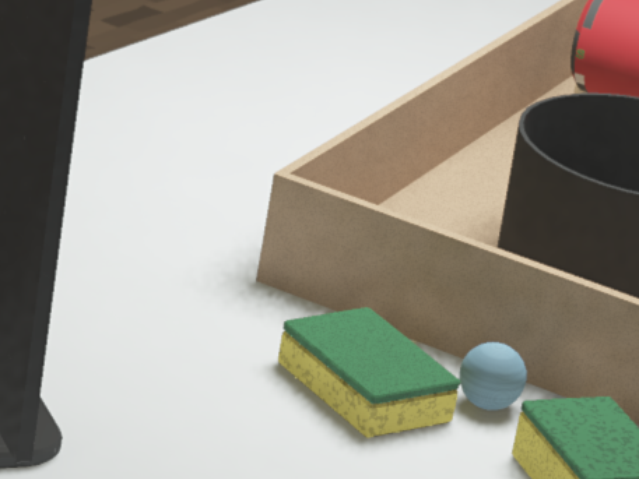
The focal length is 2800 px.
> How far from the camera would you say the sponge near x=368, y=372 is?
162 cm
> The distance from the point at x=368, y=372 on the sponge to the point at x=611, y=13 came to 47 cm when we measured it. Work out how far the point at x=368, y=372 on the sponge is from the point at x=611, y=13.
47 cm
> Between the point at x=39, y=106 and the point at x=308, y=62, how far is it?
85 cm
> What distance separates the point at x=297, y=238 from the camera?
173 cm
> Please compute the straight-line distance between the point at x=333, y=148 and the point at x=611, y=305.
23 cm
